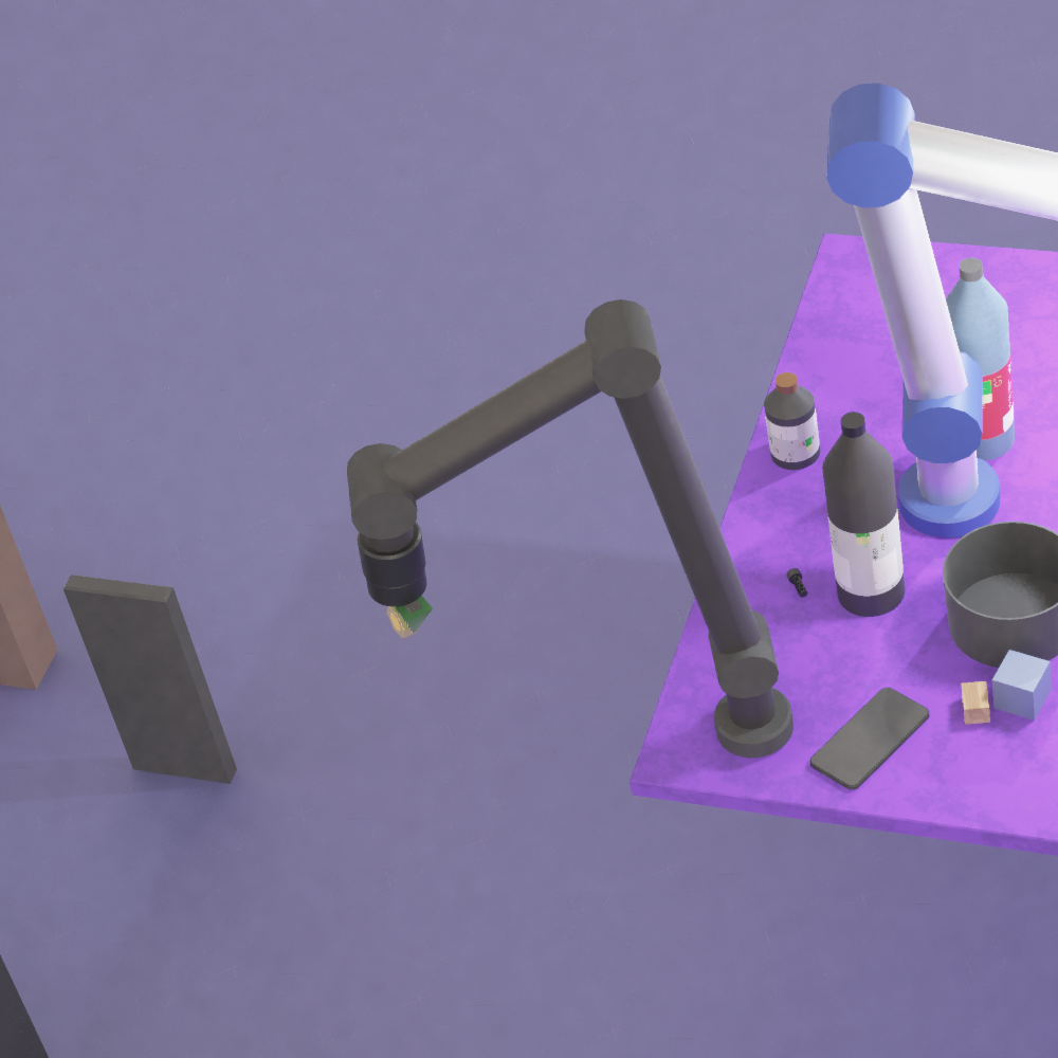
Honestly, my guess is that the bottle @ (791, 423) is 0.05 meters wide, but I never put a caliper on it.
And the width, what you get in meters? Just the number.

0.07

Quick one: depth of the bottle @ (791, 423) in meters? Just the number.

3.99

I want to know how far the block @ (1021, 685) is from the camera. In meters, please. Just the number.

3.65

